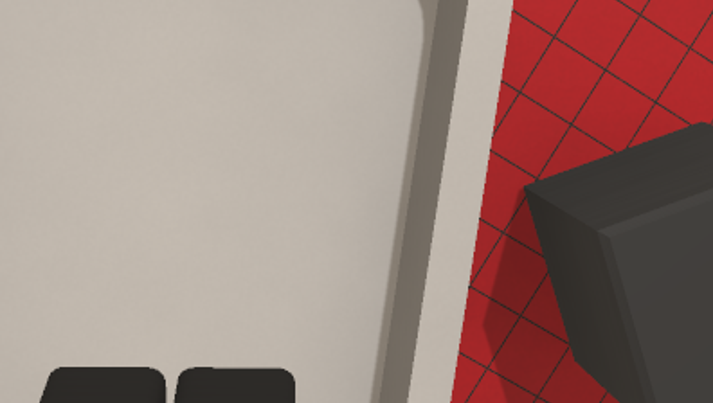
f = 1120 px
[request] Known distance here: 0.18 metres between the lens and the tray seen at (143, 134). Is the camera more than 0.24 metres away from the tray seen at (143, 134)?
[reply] no
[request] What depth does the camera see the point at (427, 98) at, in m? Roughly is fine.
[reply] 0.19 metres
